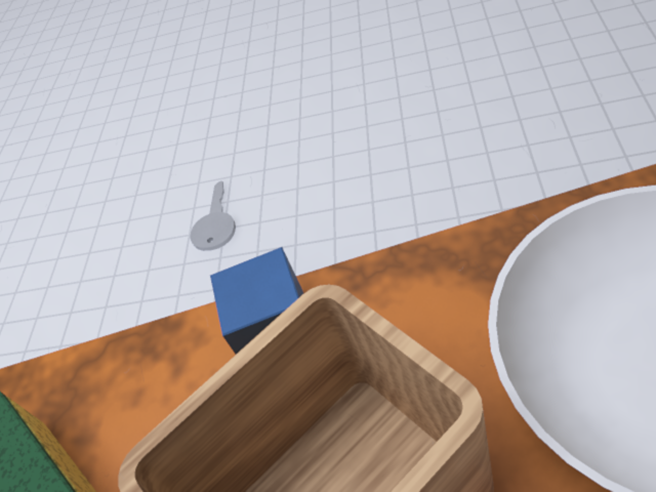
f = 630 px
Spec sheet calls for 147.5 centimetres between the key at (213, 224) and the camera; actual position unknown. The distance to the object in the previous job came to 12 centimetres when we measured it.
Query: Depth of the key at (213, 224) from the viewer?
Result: 37.8 centimetres
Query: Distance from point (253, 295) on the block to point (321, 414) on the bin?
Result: 6.1 centimetres
